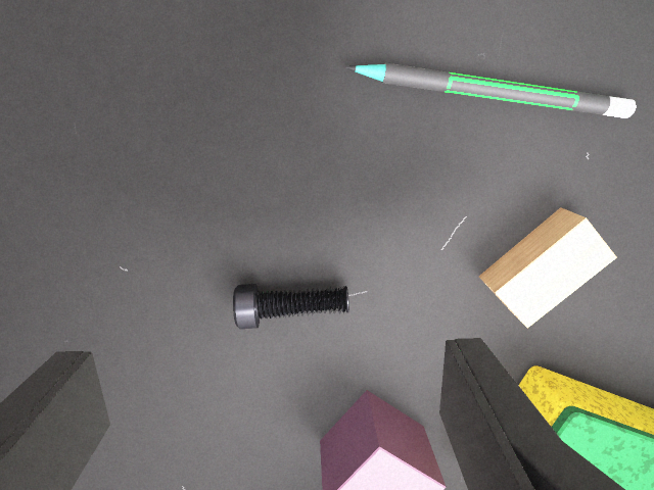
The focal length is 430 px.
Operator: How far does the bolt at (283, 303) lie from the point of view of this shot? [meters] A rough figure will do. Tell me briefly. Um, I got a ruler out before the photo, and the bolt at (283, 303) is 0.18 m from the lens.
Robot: Depth: 0.18 m.
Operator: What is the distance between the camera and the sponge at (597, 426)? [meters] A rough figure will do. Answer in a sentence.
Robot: The depth is 0.18 m.
